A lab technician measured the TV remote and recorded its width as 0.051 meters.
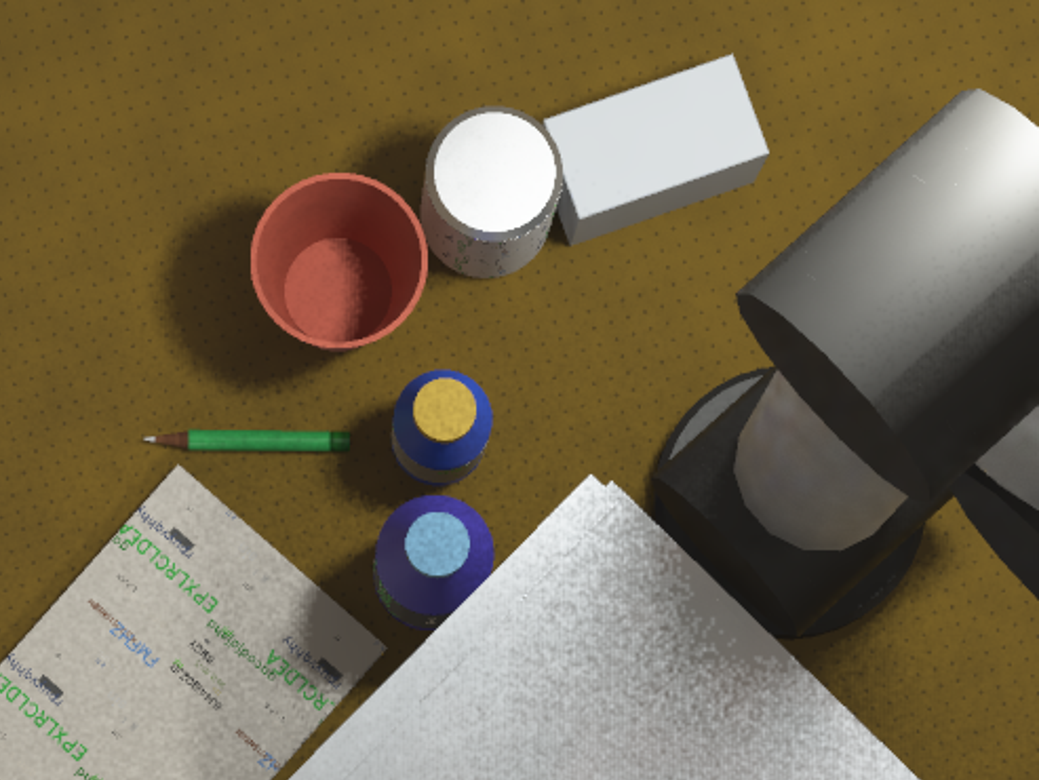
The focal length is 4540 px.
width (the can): 0.06 meters
